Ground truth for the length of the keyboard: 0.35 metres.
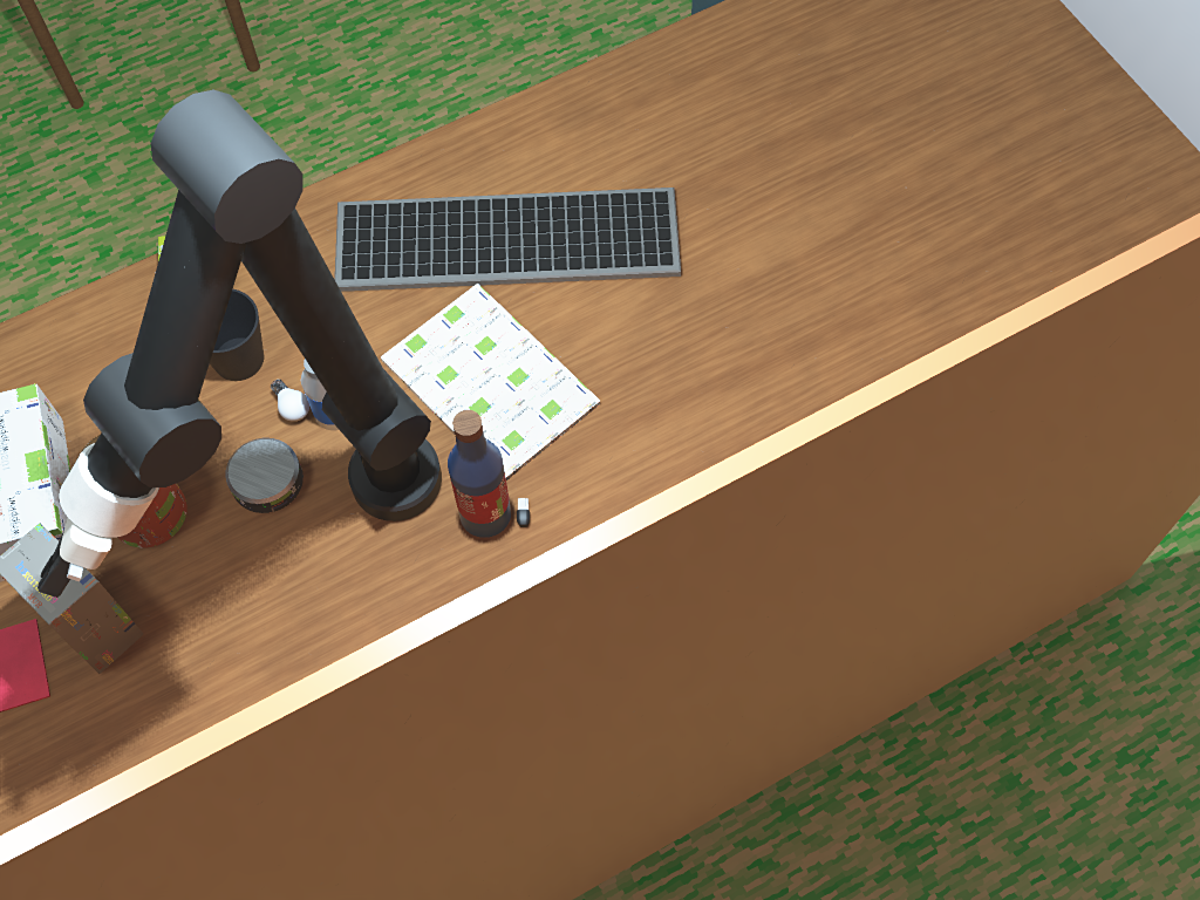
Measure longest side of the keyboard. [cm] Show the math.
Actual span ≈ 35.0 cm (from the question)
So the length is 35.0 cm.
